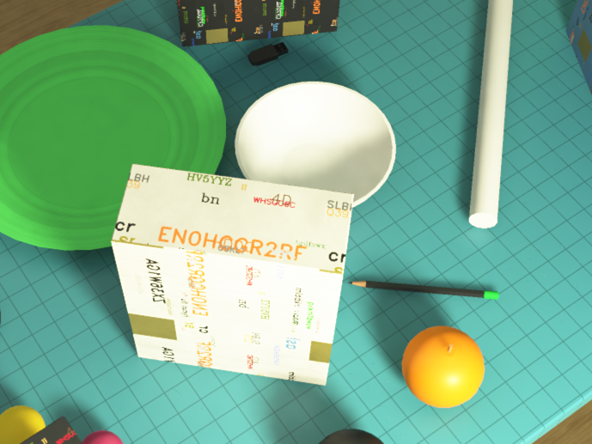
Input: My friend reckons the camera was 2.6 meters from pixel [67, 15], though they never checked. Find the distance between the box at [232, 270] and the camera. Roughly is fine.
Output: 0.7 meters.
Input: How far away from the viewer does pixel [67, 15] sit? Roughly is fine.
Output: 2.31 meters.
